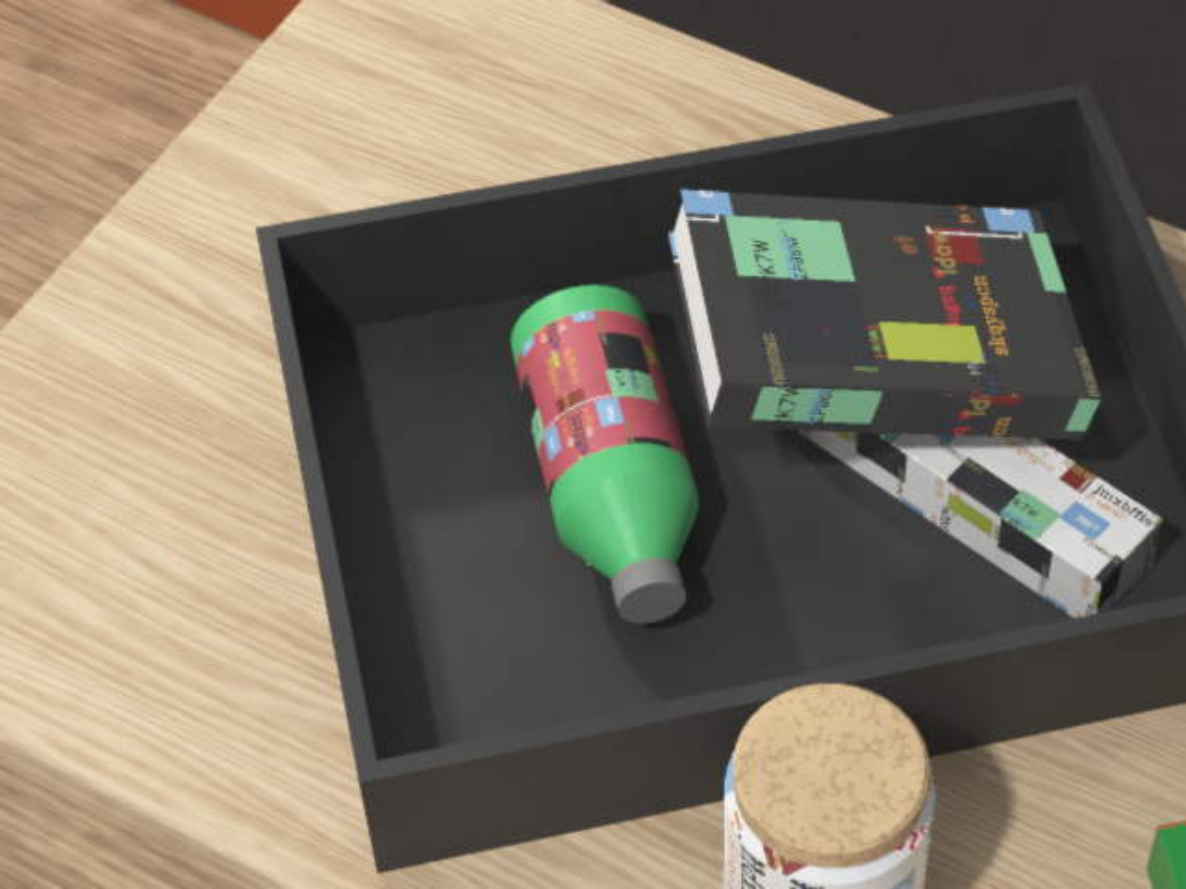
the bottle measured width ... 6.2 centimeters.
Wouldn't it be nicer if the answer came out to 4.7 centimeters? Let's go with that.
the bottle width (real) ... 6.2 centimeters.
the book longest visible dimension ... 17.4 centimeters.
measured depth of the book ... 120.7 centimeters.
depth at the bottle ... 121.1 centimeters.
